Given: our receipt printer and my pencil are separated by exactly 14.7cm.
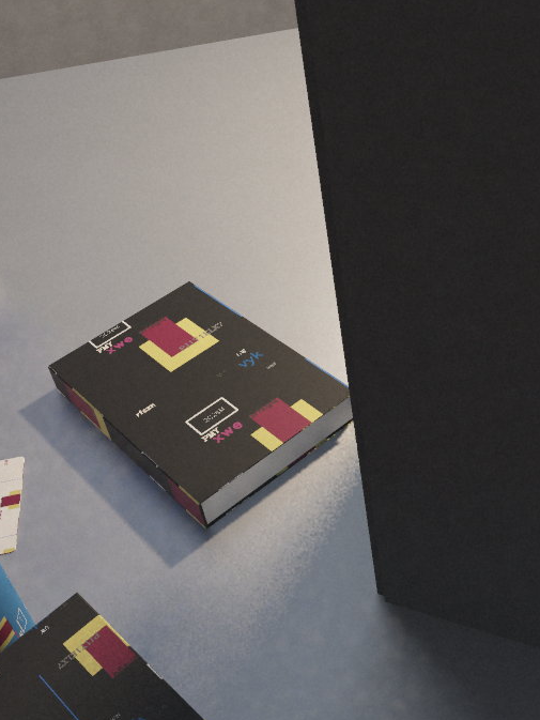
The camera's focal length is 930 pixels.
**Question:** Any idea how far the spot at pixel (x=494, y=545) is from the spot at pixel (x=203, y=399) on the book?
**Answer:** 25.4cm

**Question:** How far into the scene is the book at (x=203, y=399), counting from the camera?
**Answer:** 64.1cm

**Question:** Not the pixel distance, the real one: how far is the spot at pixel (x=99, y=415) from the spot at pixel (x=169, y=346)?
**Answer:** 7.8cm

